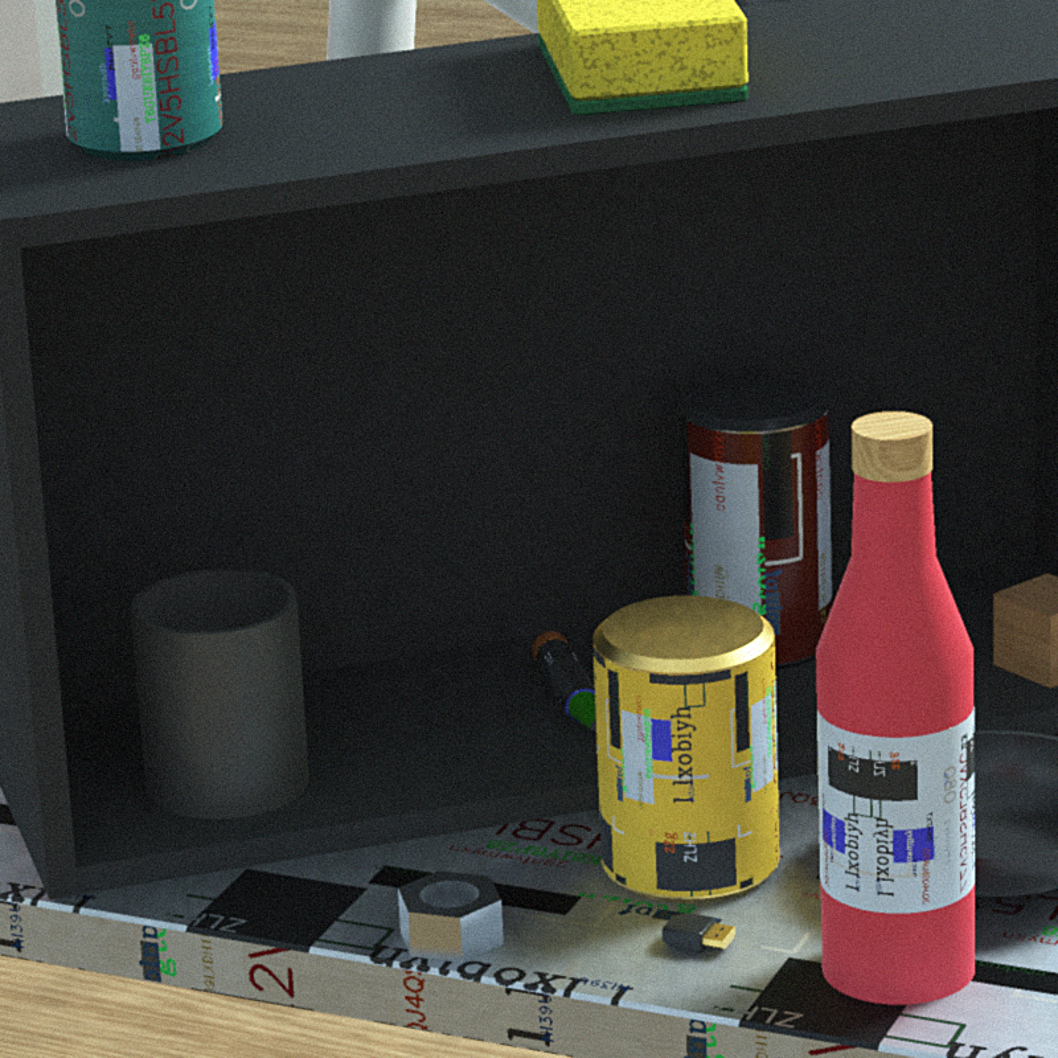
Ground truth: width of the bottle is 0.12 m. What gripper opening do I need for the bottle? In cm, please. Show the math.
Physical span = 12.0 cm (from the question)
No estimate is needed, so the answer is 12.0 cm.
